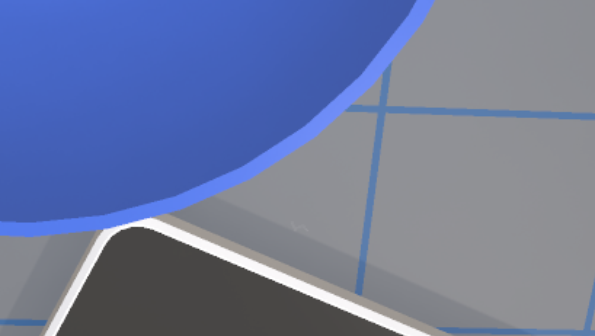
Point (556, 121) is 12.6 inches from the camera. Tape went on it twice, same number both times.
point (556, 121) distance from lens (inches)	12.6
